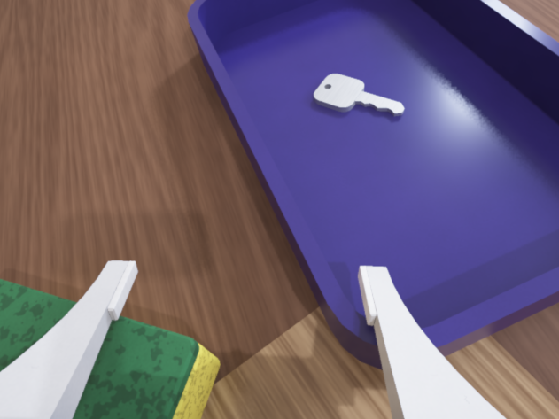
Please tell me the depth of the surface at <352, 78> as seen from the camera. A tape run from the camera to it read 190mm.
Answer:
190mm
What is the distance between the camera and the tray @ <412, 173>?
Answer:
159mm
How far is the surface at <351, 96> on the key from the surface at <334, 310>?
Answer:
111mm
